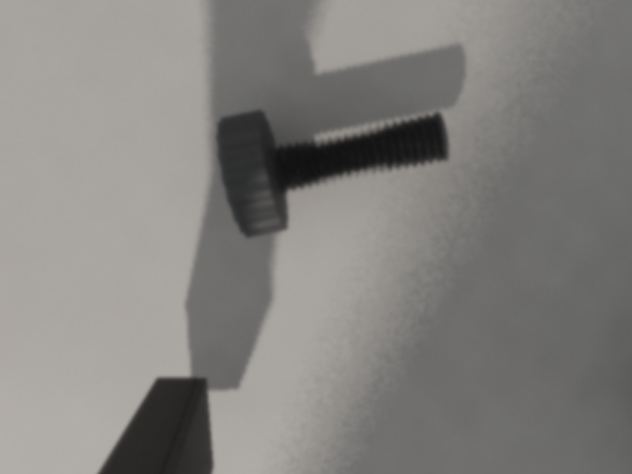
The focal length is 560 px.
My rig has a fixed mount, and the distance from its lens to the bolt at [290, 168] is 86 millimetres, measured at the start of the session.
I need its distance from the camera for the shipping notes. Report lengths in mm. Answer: 86 millimetres
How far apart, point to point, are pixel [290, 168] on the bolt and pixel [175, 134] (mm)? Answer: 24 millimetres
